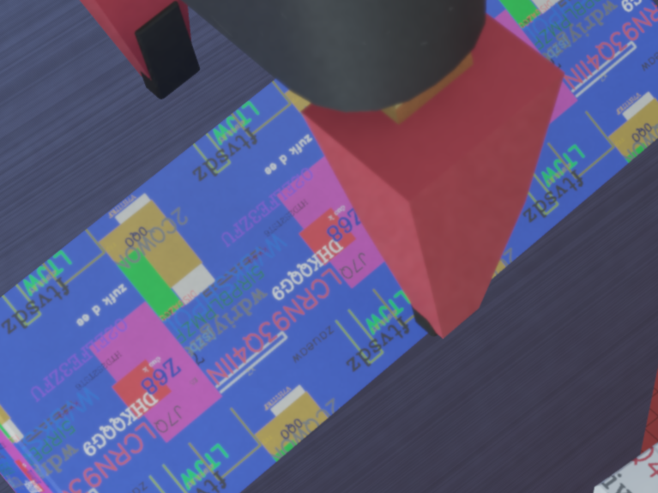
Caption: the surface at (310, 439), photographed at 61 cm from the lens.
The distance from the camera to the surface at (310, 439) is 61 cm.
